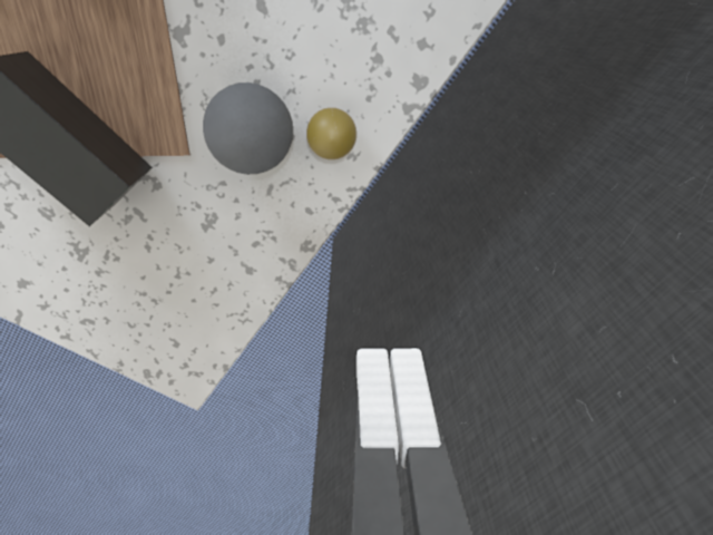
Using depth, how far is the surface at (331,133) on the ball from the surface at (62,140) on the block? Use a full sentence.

The segment joining the surface at (331,133) on the ball and the surface at (62,140) on the block has a length of 193 millimetres.

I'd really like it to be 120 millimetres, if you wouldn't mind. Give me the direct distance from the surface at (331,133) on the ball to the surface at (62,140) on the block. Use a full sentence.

Measured point to point, the surface at (331,133) on the ball and the surface at (62,140) on the block are 193 millimetres apart.

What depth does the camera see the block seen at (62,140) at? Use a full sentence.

The depth of the block seen at (62,140) is 356 millimetres.

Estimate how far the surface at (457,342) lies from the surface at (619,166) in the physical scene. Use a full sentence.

Measured point to point, the surface at (619,166) and the surface at (457,342) are 211 millimetres apart.

